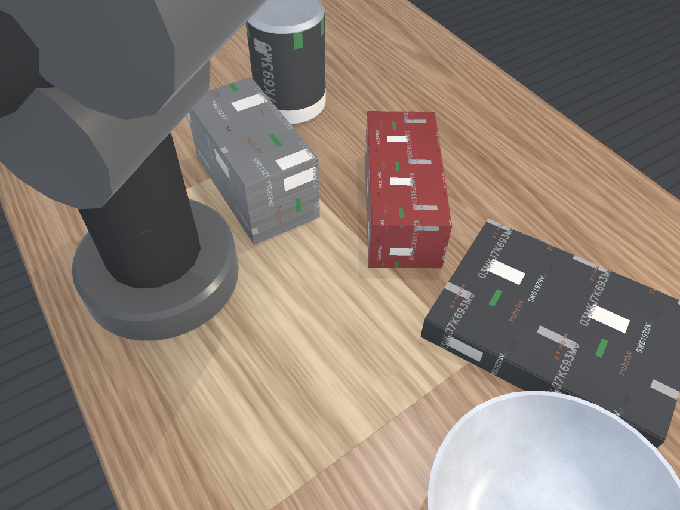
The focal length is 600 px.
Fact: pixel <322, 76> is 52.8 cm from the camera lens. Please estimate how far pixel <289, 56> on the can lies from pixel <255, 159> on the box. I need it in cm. I get 11.6 cm.
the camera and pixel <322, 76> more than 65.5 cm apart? Nope
